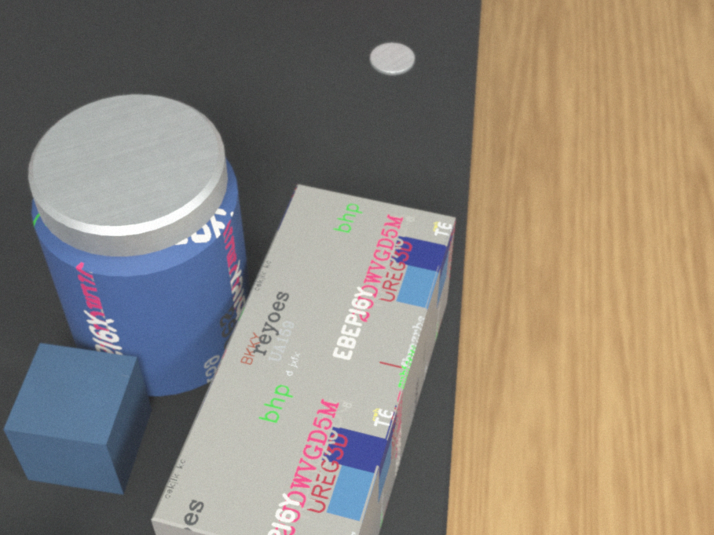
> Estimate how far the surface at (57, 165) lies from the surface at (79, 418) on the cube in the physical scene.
Approximately 0.089 m
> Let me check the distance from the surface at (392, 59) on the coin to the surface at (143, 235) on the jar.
Approximately 0.237 m
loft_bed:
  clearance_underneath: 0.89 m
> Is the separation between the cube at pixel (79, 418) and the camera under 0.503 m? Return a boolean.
True
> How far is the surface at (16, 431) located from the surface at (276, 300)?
Approximately 0.101 m
